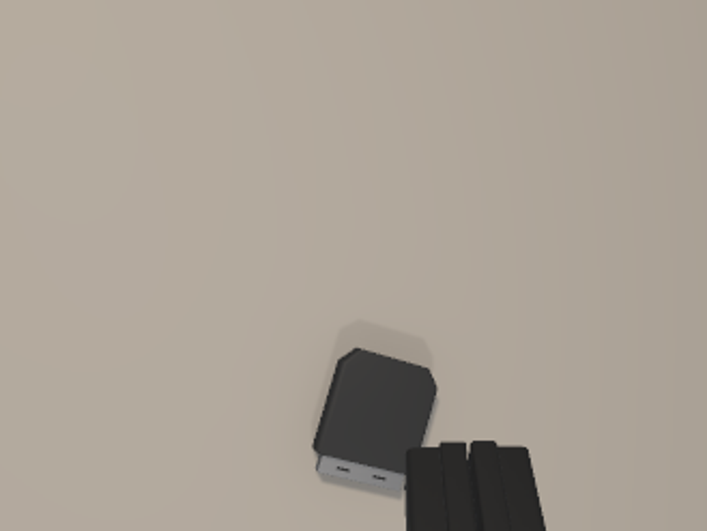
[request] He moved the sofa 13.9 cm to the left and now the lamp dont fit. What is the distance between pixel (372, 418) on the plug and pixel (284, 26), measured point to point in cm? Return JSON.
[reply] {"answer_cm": 14.1}
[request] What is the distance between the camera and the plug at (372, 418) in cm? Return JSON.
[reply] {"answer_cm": 23.8}
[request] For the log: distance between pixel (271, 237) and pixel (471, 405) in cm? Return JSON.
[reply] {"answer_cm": 9.7}
